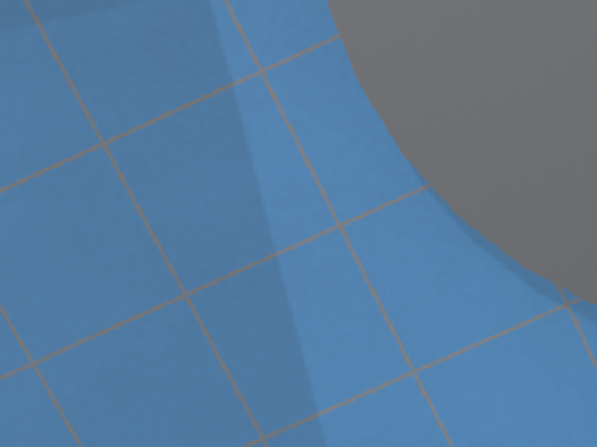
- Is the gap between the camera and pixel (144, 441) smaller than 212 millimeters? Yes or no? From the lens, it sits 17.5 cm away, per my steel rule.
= yes
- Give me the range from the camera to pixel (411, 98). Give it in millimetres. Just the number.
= 158
